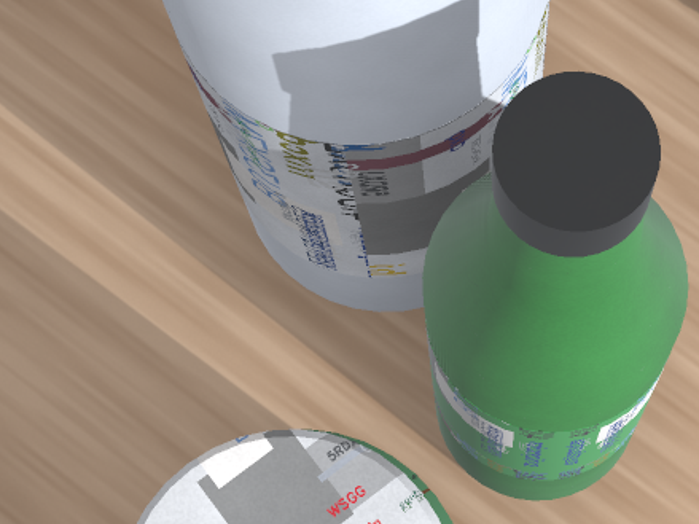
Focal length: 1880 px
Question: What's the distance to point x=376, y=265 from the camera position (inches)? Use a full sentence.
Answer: The camera sees point x=376, y=265 at a depth of 20.2 inches.

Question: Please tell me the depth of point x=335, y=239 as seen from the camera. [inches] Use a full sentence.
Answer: The depth of point x=335, y=239 is 19.4 inches.

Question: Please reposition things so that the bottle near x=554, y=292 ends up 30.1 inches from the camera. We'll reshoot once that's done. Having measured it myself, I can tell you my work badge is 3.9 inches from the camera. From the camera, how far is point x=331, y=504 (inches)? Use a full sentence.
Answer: The depth of point x=331, y=504 is 16.7 inches.

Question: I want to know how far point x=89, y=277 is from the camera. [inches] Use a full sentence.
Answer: Relative to the camera, point x=89, y=277 sits at a depth of 22.6 inches.

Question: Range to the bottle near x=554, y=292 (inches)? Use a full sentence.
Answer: The distance from the camera to the bottle near x=554, y=292 is 14.5 inches.

